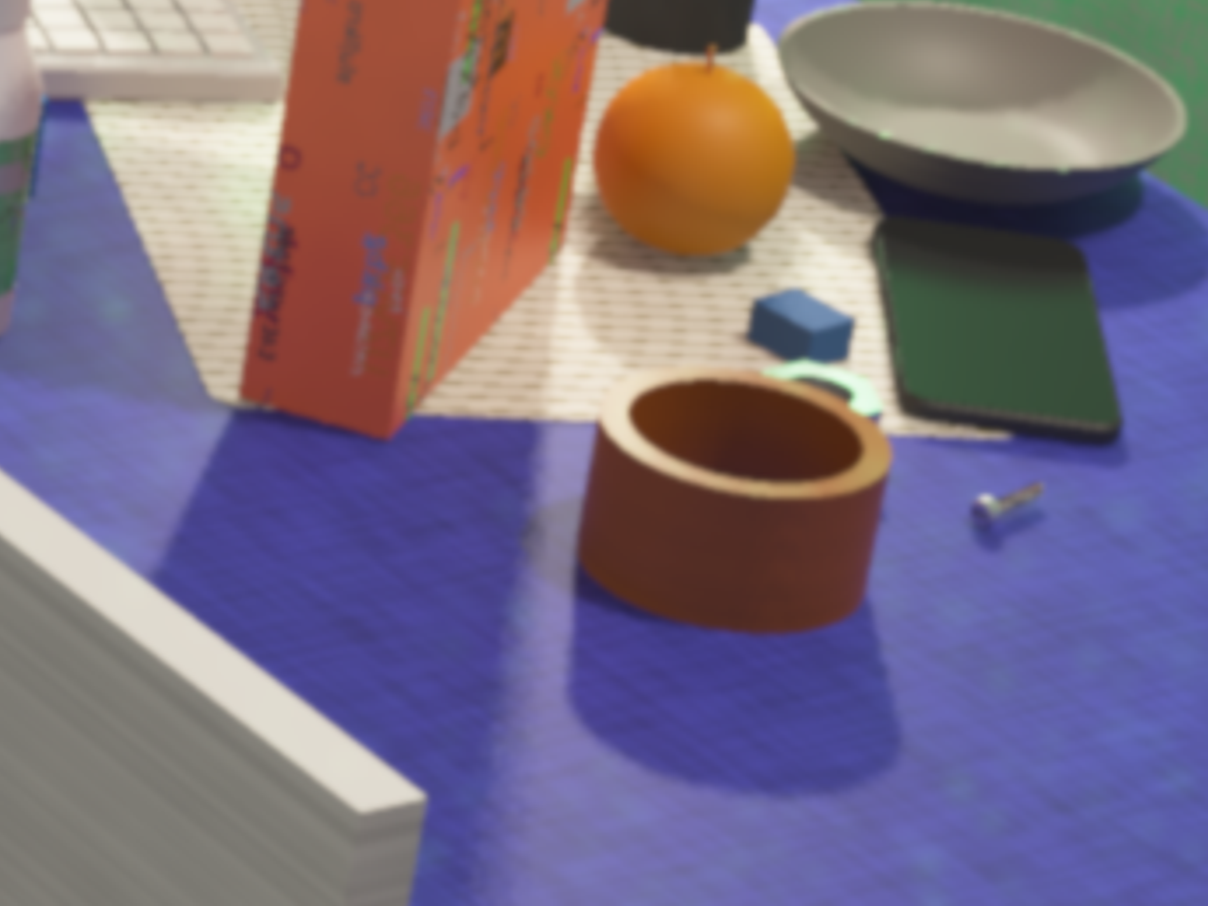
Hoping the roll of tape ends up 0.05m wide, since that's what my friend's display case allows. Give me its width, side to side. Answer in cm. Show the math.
Distance: about 227.5 cm
Endpoints: (590, 472), (875, 528)
Size in pixels = sqrt((875 - 590)^2 + (528 - 472)^2) = 290 px
Focal length: about 7270 px
Actual size = distance * size in pixels / focal length = 227.5 * 290 / 7270 = 9.1 cm
